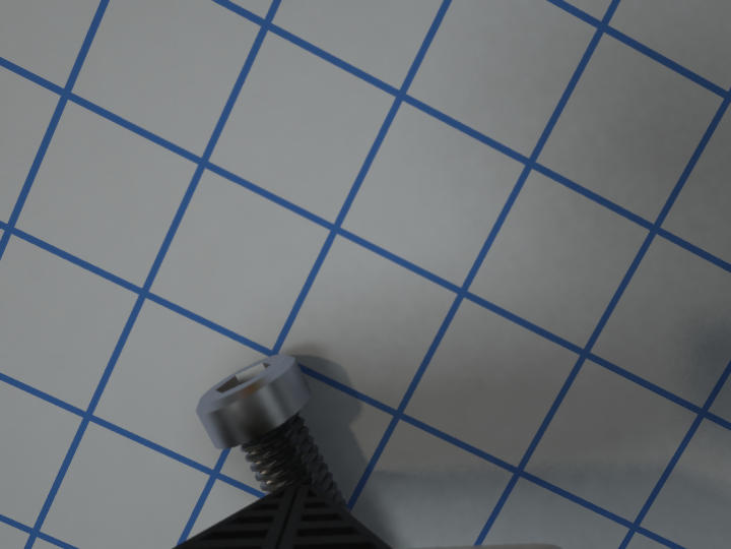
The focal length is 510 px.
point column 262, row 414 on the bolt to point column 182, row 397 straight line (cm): 4.4
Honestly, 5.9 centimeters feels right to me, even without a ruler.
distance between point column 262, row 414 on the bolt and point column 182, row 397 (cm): 4.4
